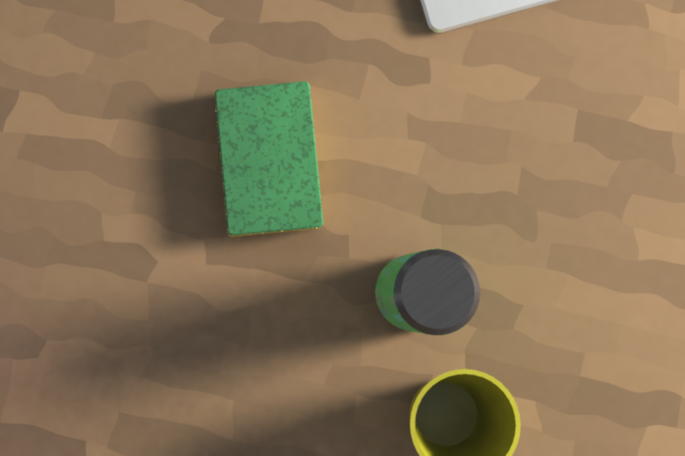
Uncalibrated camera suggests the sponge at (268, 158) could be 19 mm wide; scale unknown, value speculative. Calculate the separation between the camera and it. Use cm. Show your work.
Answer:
True size ≈ 6.5 cm
Edges: (221, 163), (316, 154)
Size in the image = √((316 - 221)² + (163 - 154)²) = 95 px
Focal length ≈ 1660 px
Depth = focal length × true size / size in the image = 1660 × 6.5 / 95 = 113.6 cm
